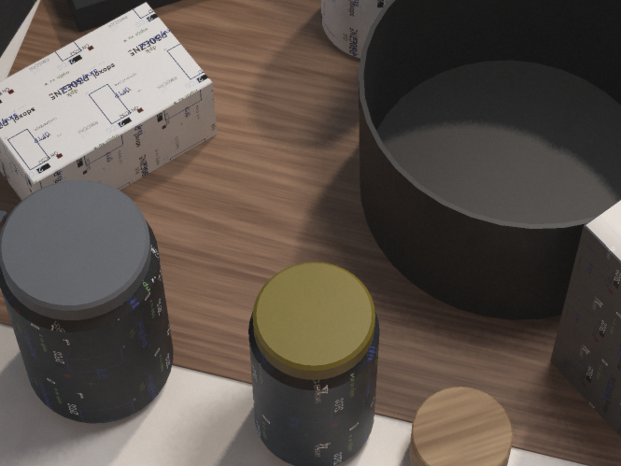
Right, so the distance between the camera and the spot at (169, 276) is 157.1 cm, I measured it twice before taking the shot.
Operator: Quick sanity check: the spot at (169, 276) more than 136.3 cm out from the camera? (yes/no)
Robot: Yes.
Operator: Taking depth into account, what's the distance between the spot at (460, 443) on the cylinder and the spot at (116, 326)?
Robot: The distance from the spot at (460, 443) on the cylinder to the spot at (116, 326) is 29.3 cm.
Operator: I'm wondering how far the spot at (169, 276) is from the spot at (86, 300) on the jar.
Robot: The distance from the spot at (86, 300) on the jar to the spot at (169, 276) is 24 cm.
